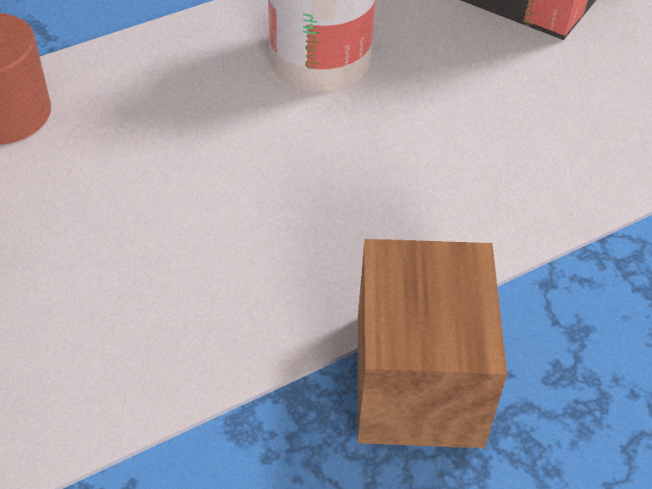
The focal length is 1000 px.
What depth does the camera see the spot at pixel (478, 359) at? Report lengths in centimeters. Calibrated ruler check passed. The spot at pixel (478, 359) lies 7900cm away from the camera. Roughly 36.2cm. The 7900cm figure must have the wrong number or unit.
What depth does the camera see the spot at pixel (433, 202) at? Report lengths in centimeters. Roughly 48.3cm.
